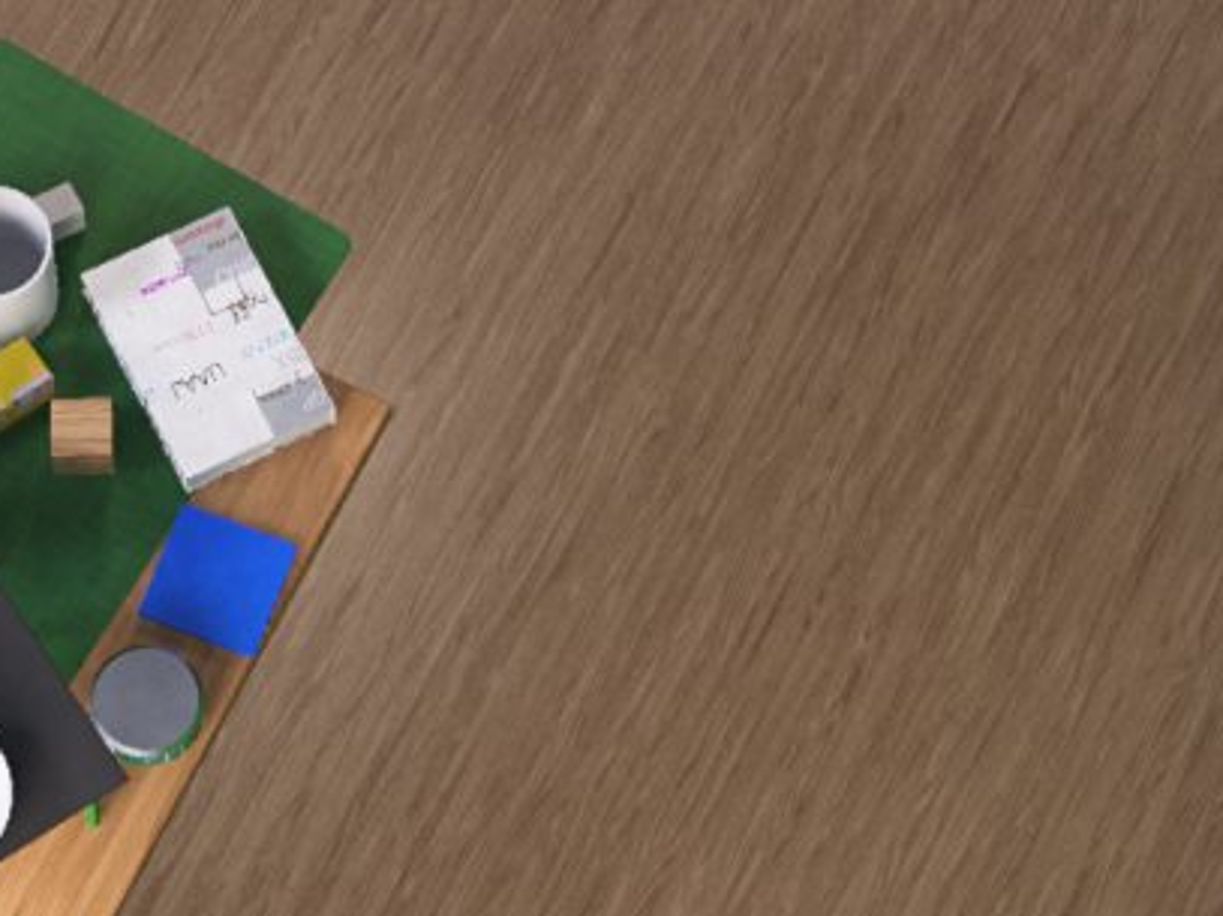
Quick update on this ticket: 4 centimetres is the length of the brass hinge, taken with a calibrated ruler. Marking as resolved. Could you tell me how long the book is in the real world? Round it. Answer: 18 centimetres
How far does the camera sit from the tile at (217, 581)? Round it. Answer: 356 centimetres
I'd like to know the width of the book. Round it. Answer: 13 centimetres
